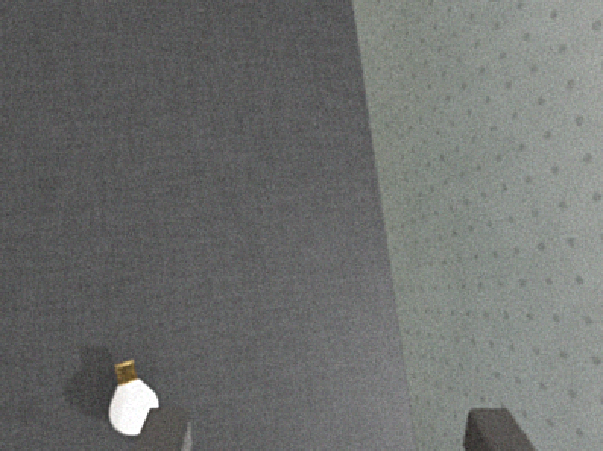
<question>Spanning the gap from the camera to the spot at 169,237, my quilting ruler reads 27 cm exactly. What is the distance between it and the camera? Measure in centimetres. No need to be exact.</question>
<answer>27 cm</answer>
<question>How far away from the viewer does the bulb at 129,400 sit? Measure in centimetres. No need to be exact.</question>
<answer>Roughly 23 cm</answer>
